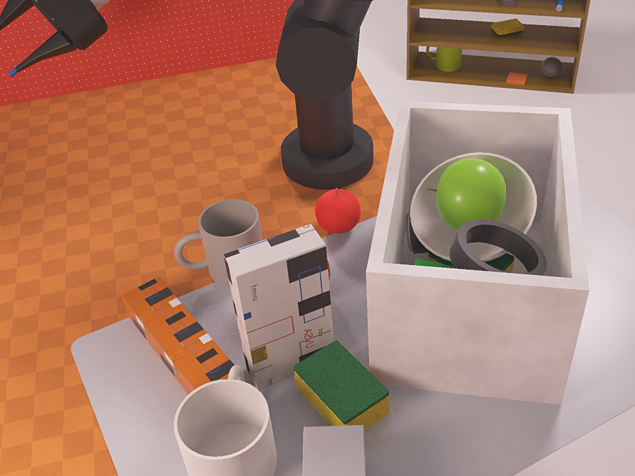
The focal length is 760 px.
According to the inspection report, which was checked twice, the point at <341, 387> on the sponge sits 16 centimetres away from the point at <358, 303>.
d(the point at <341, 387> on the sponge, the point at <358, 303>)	16 centimetres
